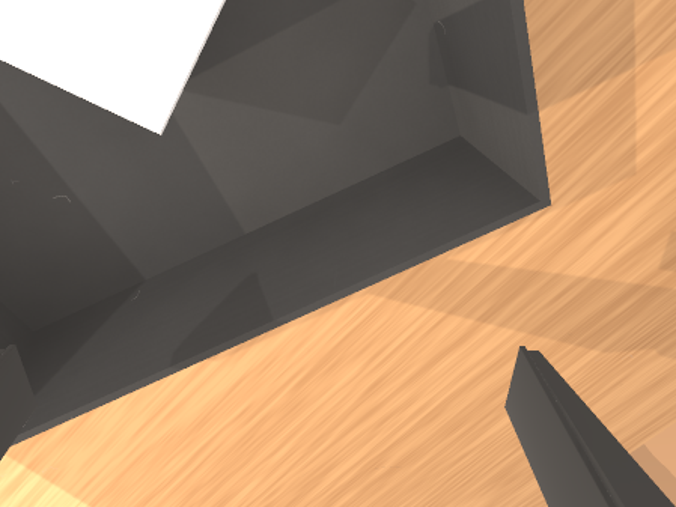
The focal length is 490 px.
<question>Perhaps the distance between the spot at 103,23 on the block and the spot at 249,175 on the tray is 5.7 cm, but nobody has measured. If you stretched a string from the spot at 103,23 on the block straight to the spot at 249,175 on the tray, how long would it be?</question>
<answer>~6.7 cm</answer>
